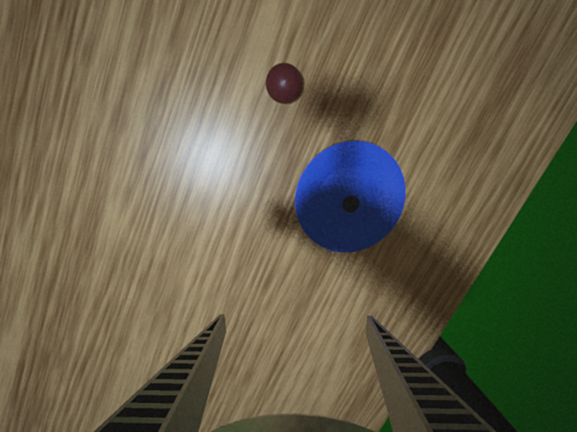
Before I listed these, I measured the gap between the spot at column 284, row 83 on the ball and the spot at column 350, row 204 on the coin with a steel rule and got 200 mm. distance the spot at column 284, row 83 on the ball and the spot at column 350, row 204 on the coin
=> No need to estimate: it's 200 mm.
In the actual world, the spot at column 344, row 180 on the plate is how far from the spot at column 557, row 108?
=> I get 359 mm.
